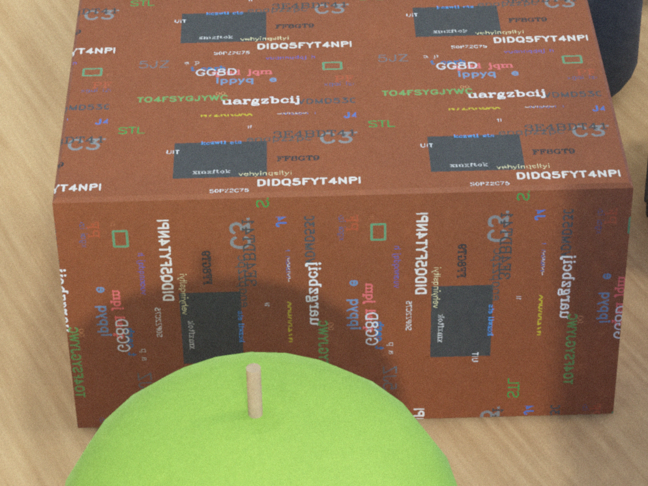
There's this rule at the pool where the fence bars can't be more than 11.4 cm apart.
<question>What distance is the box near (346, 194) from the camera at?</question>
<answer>~42.5 cm</answer>
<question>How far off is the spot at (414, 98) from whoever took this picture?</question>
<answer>~45.2 cm</answer>
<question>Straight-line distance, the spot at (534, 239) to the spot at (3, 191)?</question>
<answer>~16.1 cm</answer>
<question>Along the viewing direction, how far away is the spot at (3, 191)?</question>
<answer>~53.4 cm</answer>
